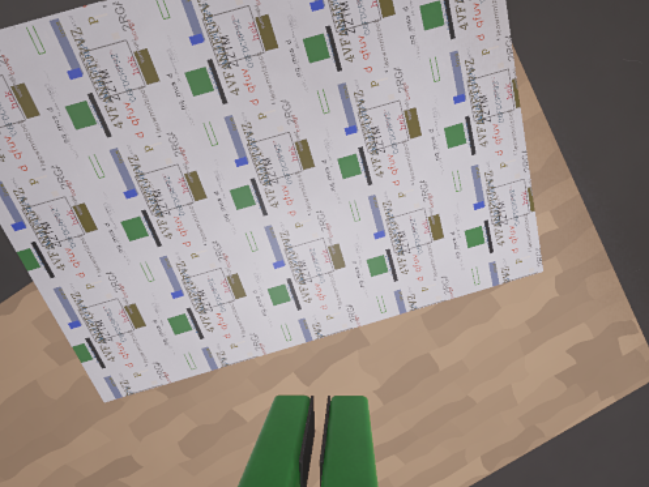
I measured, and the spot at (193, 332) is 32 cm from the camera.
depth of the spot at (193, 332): 32 cm
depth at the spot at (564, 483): 37.6 cm
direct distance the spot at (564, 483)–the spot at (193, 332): 39.1 cm
